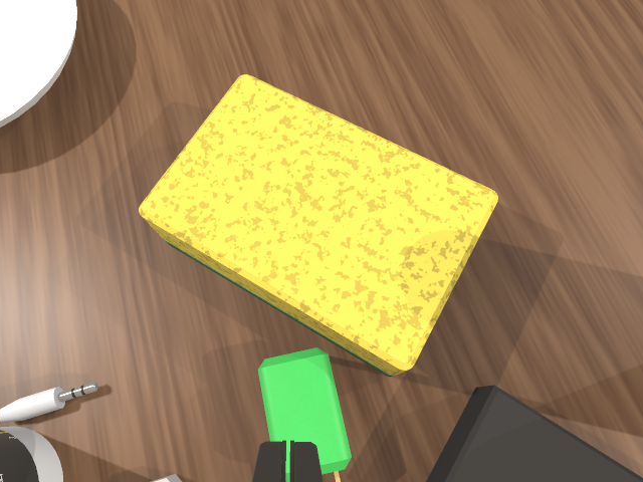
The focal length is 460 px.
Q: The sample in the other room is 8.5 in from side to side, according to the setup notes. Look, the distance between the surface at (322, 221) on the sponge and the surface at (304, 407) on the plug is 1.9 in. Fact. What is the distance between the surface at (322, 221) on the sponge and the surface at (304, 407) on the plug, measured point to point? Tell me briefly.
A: I get 1.9 in.
